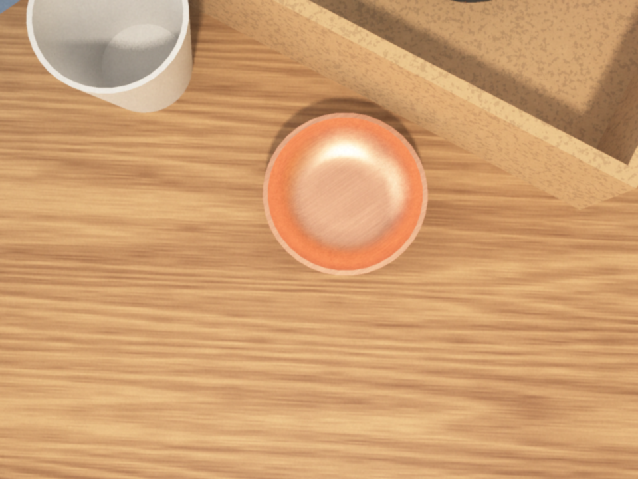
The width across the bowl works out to 100 millimeters.
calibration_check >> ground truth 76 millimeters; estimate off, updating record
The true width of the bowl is 76 millimeters.
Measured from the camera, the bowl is 315 millimeters away.
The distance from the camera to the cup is 324 millimeters.
